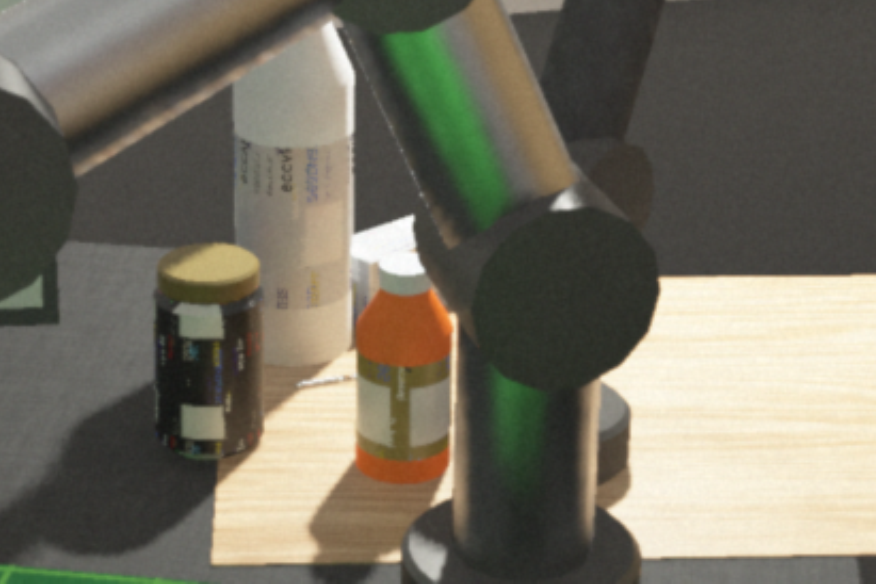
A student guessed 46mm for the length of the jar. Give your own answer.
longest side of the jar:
125mm
